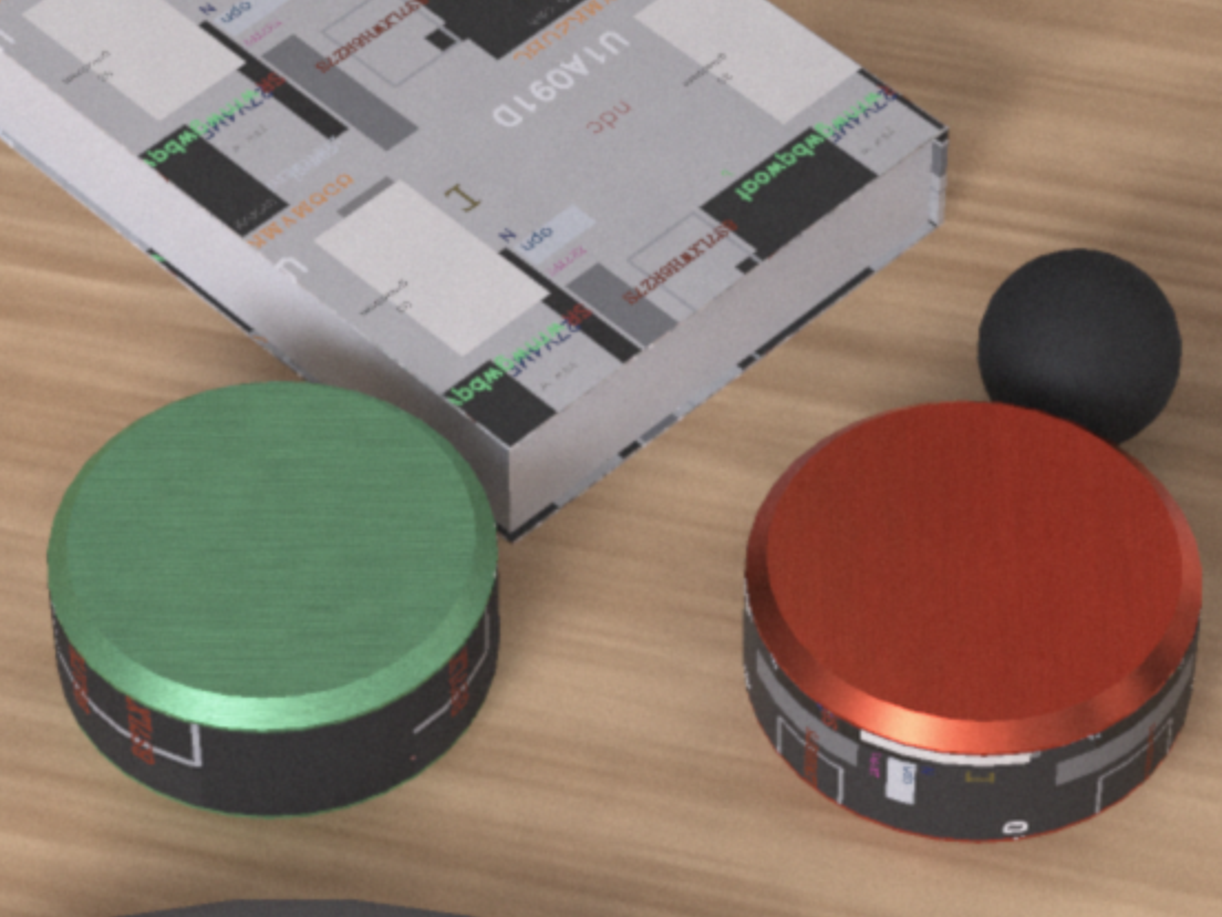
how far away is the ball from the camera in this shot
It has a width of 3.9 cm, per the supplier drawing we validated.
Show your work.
Physical span = 3.9 cm (from the question)
Edge pixels: (989, 305), (1179, 371)
Span in pixels = sqrt((1179 - 989)**2 + (371 - 305)**2) = 201 px
Focal length ~ 5840 px
Depth = focal length * physical span / span in pixels = 5840 * 3.9 / 201 = 113.3 cm
